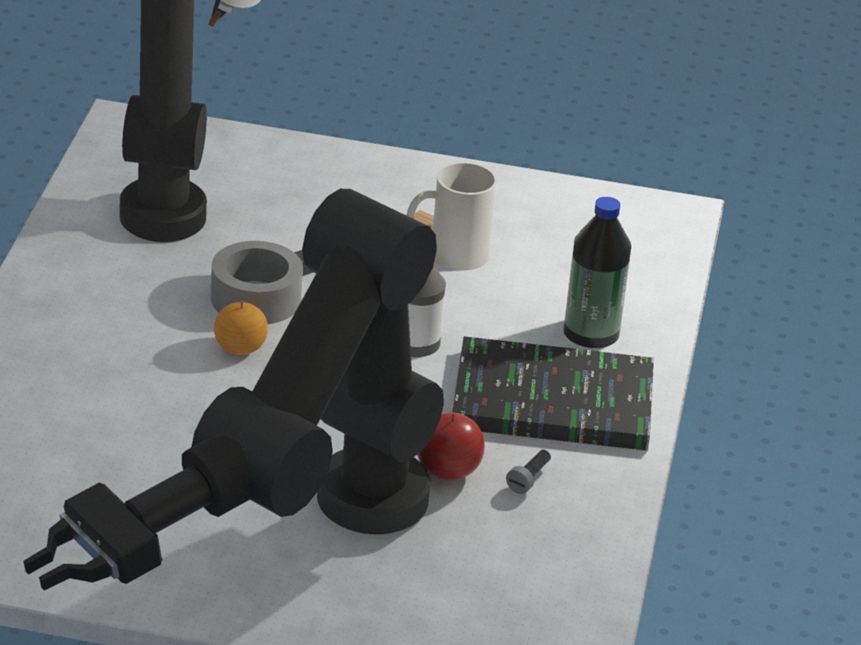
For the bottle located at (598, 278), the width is 0.07m.
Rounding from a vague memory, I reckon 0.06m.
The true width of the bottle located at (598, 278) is 0.07m.
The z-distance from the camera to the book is 3.34m.
